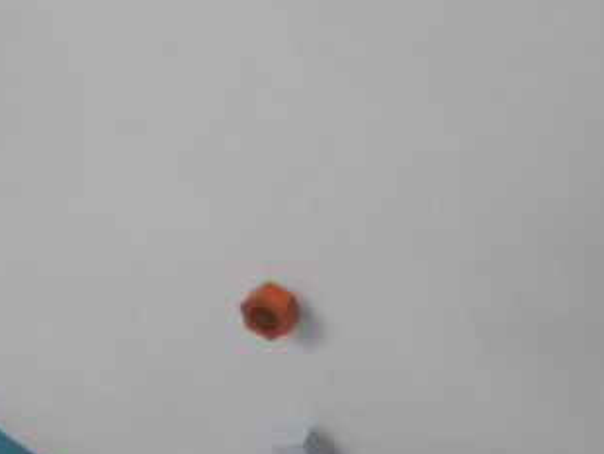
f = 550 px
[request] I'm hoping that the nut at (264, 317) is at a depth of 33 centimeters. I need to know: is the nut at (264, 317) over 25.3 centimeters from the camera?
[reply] nope
